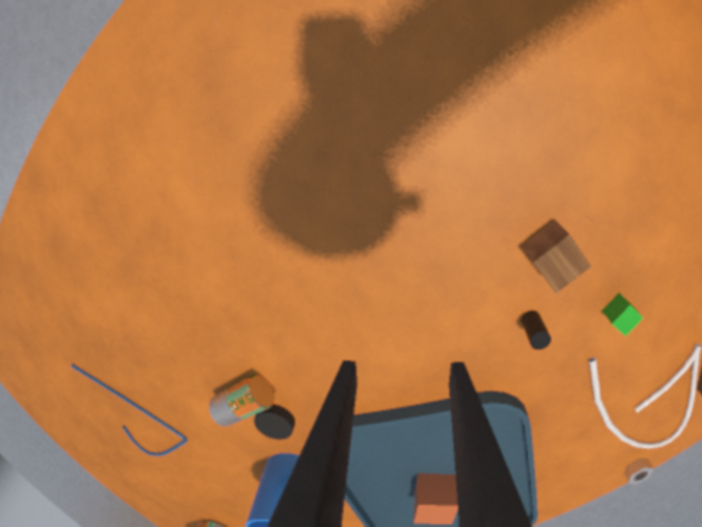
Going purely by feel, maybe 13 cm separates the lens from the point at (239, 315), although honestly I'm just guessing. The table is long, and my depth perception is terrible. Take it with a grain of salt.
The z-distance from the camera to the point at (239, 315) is 33.3 cm.
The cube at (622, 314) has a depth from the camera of 25.8 cm.
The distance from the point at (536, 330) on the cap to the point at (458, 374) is 19.8 cm.
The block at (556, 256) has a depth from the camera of 23.8 cm.
